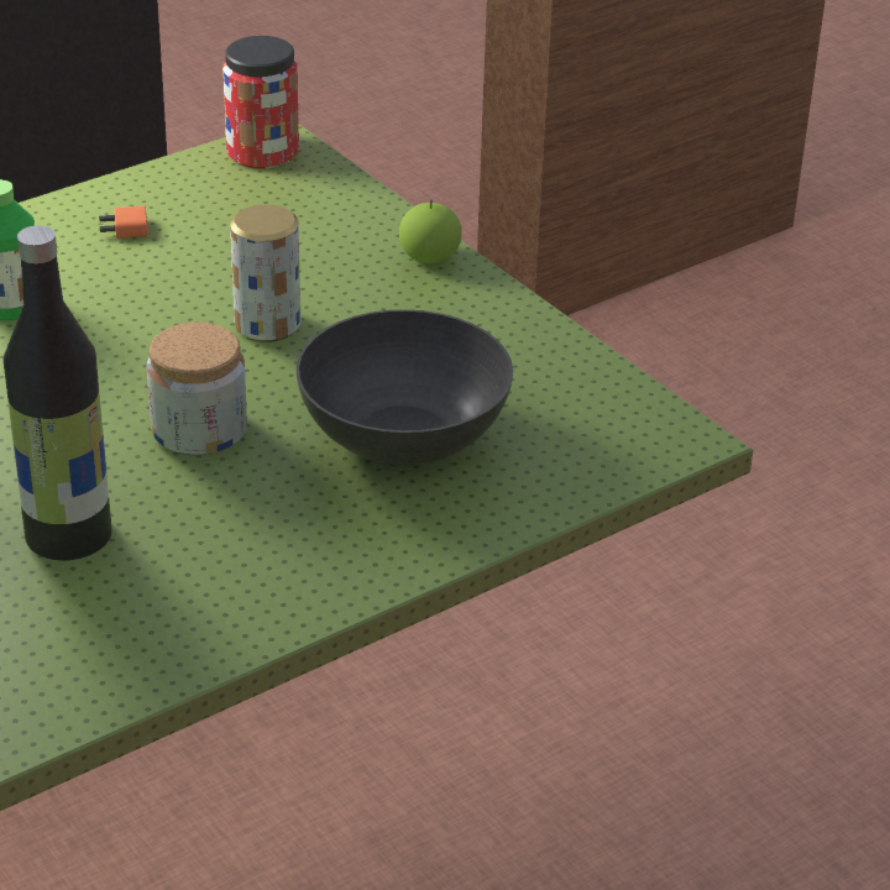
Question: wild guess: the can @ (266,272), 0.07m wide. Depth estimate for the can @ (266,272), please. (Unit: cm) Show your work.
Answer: True size: about 6.4 cm
Endpoints: (233, 274), (299, 272)
Size in pixels = sqrt((299 - 233)^2 + (274 - 272)^2) = 66 px
Focal length: about 2090 px
Depth = focal length * true size / size in pixels = 2090 * 6.4 / 66 = 202.7 cm
